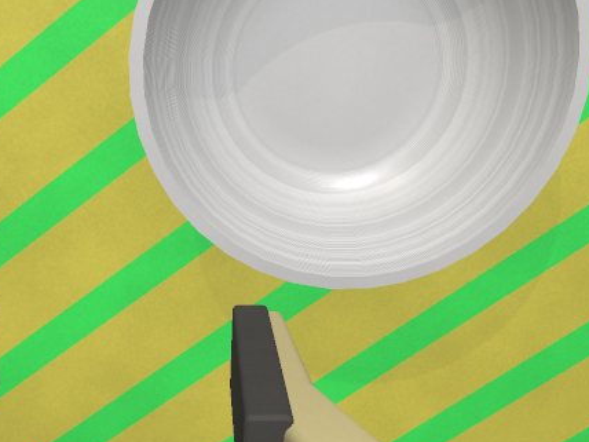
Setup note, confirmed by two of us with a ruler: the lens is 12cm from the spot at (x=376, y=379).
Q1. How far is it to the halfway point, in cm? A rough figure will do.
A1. 6

